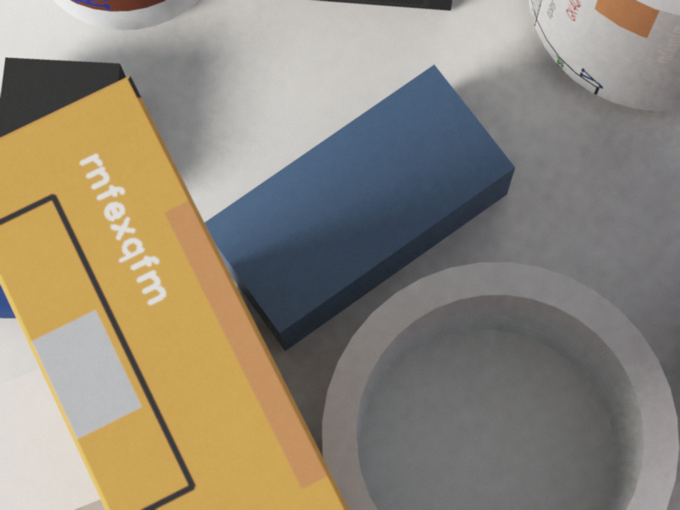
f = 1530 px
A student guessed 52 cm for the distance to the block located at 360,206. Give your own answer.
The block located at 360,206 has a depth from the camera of 44.1 cm.
